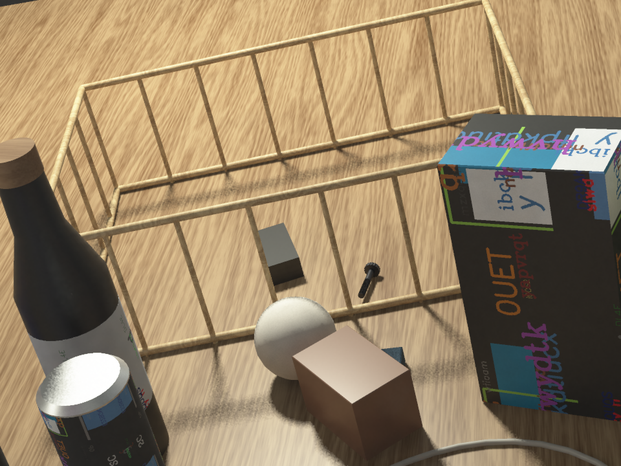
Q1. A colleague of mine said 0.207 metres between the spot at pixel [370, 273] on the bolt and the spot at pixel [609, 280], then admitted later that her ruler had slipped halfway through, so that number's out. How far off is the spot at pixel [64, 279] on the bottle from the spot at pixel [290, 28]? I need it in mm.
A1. Approx. 728 millimeters.

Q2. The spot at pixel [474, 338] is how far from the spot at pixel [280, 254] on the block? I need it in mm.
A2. Approx. 241 millimeters.

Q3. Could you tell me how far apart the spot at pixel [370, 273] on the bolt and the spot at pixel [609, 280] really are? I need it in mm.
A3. Approx. 268 millimeters.

